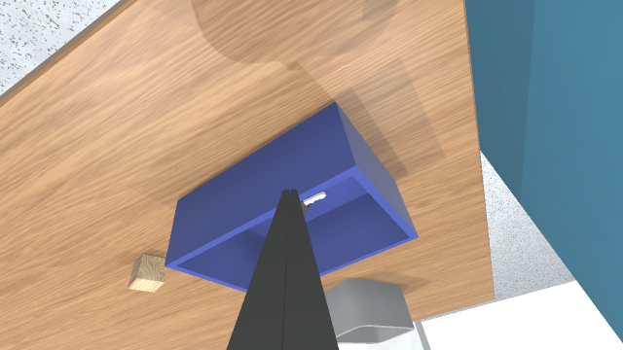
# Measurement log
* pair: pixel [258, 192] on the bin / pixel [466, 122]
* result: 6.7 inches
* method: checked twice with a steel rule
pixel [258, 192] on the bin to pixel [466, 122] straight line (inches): 6.7
